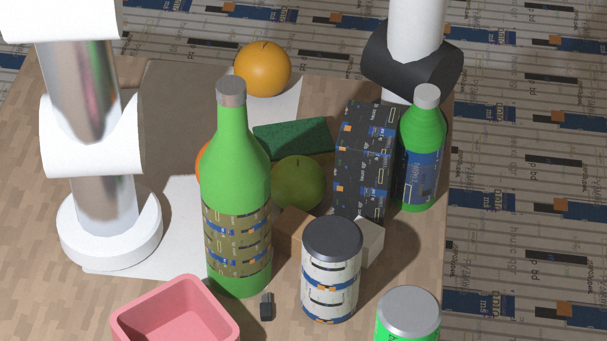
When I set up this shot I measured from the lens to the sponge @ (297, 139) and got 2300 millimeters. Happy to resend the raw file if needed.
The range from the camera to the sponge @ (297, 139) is 2300 millimeters.
